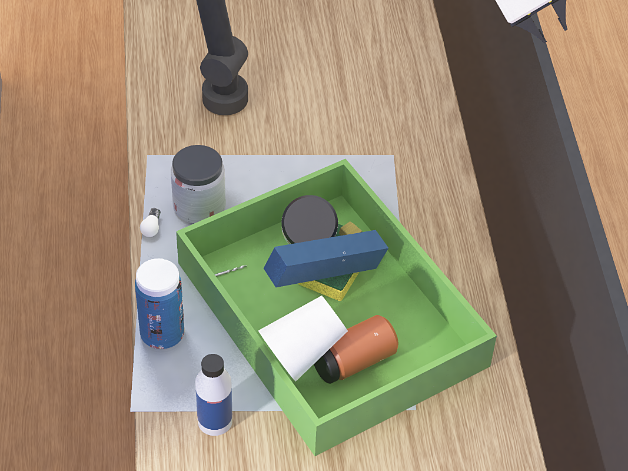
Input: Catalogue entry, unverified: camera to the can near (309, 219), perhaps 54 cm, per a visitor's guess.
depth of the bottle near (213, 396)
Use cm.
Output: 192 cm.
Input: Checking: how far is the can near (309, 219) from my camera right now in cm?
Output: 215 cm.
